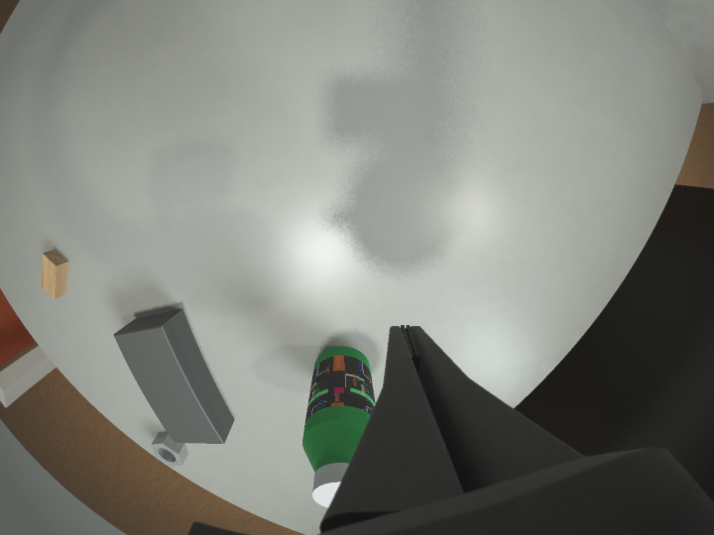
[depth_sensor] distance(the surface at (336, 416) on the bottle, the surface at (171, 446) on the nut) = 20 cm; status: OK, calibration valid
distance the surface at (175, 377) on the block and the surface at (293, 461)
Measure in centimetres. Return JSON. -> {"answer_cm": 13.1}
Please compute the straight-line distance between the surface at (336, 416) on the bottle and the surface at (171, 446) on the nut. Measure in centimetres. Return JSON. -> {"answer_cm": 20}
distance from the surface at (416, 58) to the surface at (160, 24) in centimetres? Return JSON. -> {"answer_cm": 18.4}
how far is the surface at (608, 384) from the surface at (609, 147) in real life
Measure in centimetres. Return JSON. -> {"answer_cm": 30.4}
